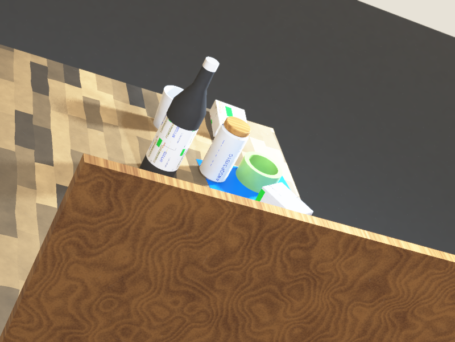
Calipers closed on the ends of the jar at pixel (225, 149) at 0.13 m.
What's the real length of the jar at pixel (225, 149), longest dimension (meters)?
0.13 m

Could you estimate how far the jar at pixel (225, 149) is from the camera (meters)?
1.86 m

